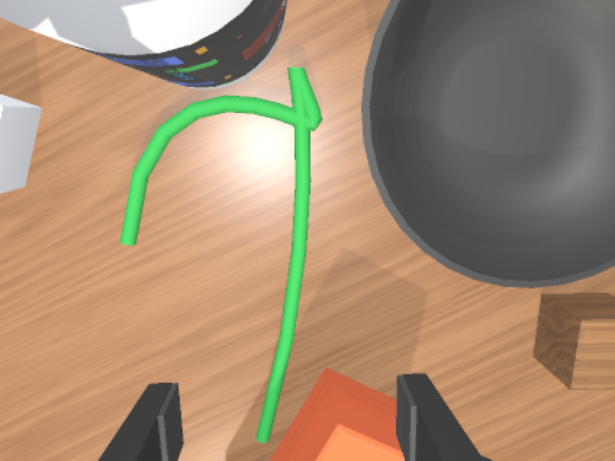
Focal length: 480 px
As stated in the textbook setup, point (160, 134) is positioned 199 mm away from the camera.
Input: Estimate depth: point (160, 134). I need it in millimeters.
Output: 199 mm.
